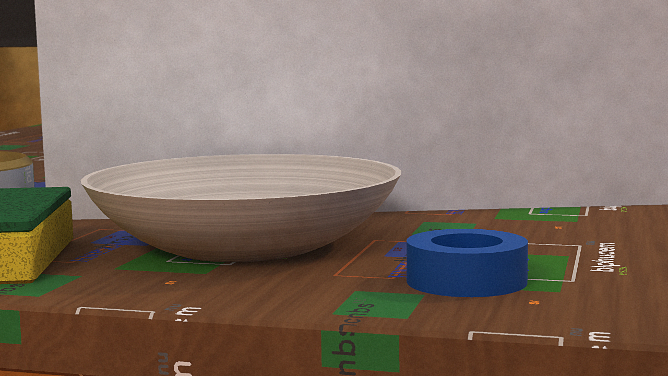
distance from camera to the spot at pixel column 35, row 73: 3.102 m.
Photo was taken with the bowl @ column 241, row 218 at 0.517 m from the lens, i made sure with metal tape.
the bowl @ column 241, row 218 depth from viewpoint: 0.517 m.
